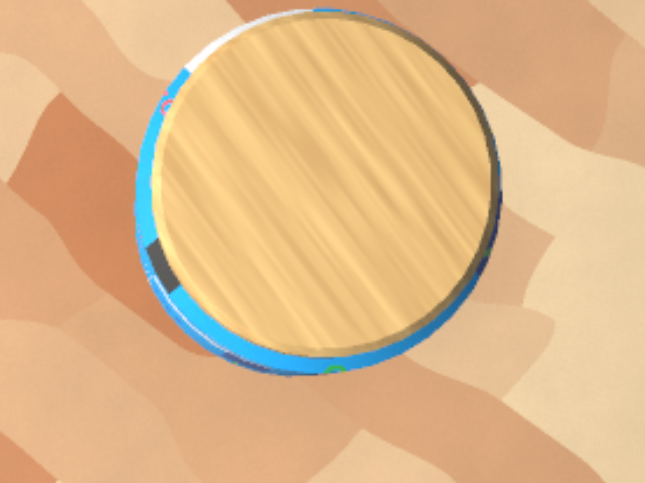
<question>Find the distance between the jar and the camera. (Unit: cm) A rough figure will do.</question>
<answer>57</answer>
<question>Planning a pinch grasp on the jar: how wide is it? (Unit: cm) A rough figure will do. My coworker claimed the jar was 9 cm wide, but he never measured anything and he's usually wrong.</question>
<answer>8</answer>
